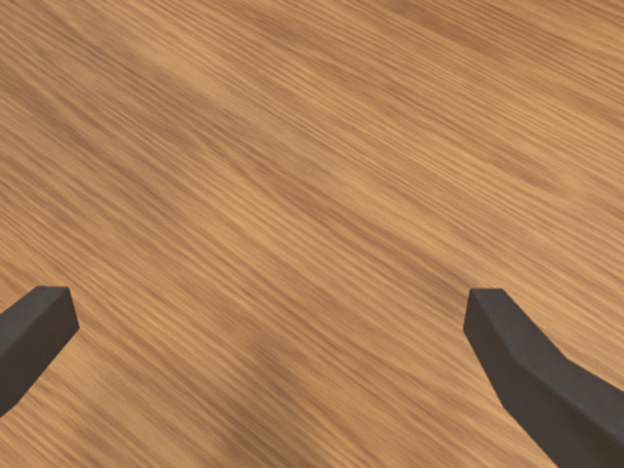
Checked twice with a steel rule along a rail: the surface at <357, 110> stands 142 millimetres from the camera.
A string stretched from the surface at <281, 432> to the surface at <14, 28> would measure 162 millimetres.
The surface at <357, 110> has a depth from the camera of 142 millimetres.
